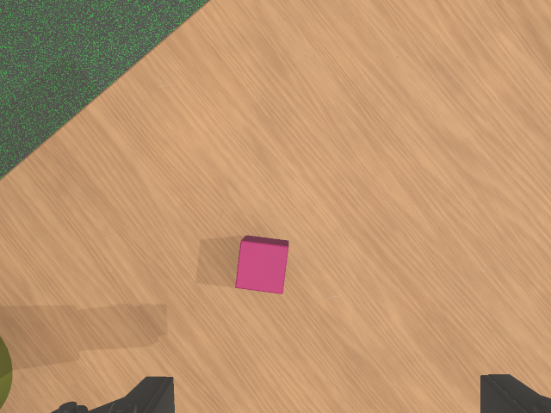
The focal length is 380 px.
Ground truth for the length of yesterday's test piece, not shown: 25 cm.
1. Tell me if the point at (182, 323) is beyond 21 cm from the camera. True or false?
true
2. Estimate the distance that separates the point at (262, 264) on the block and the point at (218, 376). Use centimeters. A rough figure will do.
approx 10 cm
